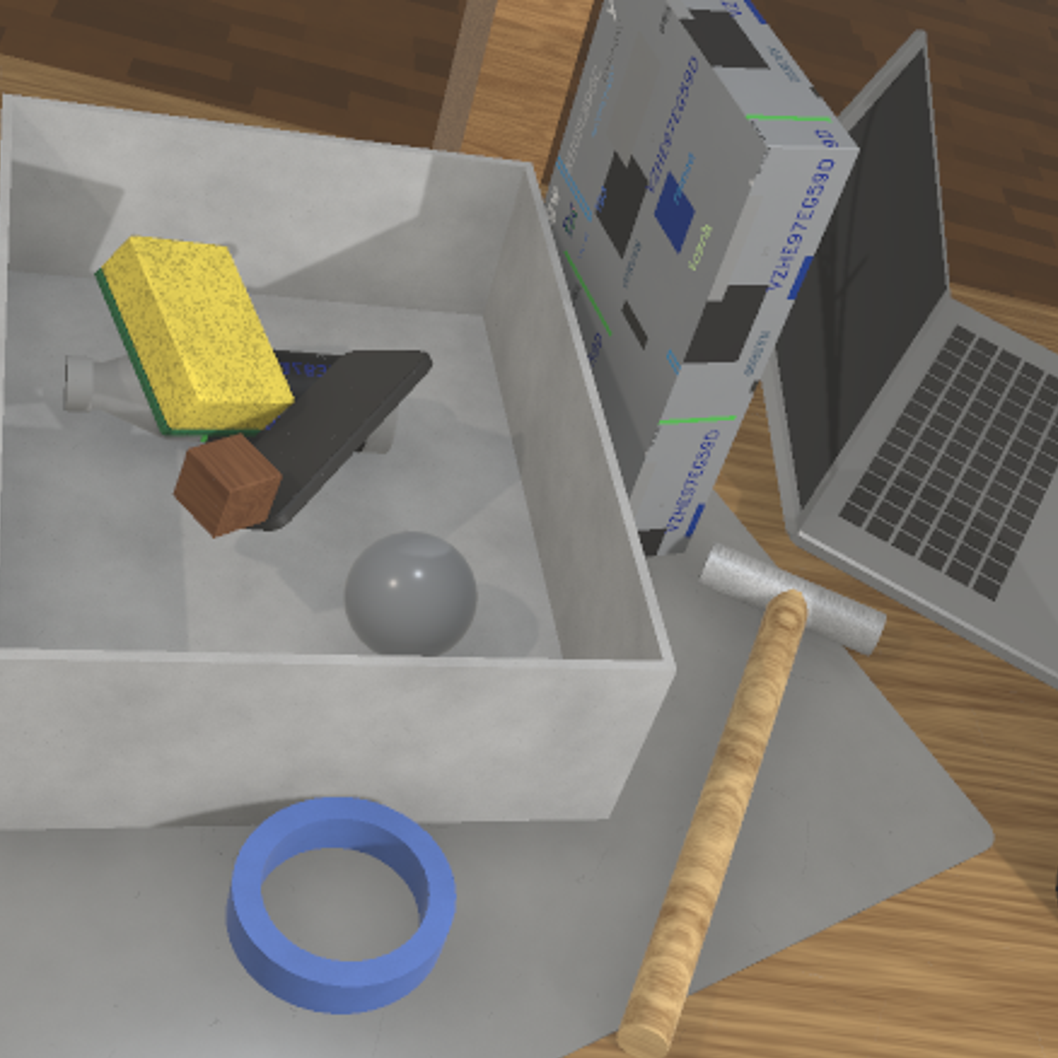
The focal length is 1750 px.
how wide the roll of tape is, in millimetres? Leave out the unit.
97
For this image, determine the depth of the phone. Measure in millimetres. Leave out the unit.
918
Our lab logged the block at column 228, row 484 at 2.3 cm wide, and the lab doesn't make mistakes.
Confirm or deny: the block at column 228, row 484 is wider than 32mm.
no
